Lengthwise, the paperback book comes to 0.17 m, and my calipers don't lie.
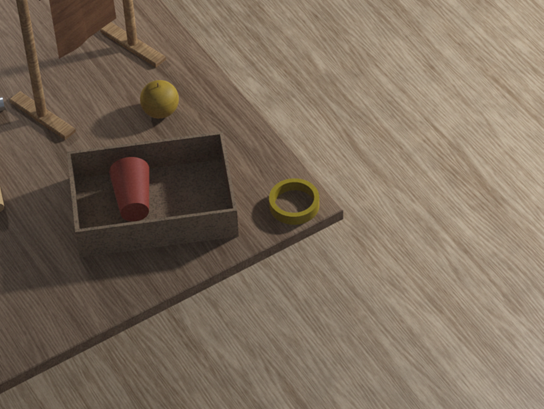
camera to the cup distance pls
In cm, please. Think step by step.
Real size: about 12.3 cm
Endpoints: (129, 157), (129, 221)
Apparent size = 221 - 157 = 64 px
Focal length: about 1850 px
Depth = focal length * real size / apparent size = 1850 * 12.3 / 64 = 355.5 cm
